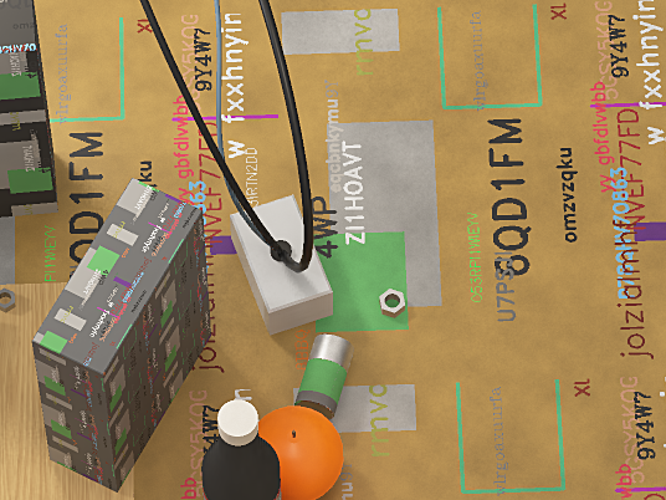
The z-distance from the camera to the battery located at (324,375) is 3.54 meters.
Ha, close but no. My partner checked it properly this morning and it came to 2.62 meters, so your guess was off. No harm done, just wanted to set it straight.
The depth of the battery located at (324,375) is 2.62 meters.
